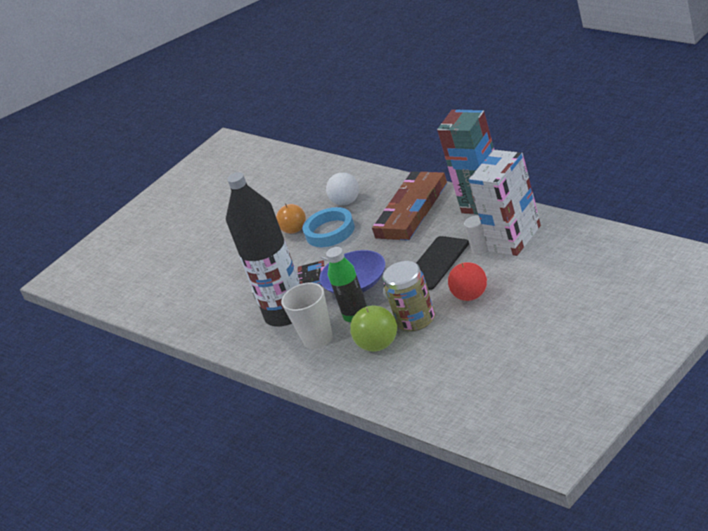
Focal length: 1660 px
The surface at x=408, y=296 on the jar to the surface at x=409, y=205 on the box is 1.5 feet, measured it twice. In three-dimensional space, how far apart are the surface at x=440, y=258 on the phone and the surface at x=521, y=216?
Approx. 0.7 feet.
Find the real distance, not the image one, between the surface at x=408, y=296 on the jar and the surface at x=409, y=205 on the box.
1.5 feet.
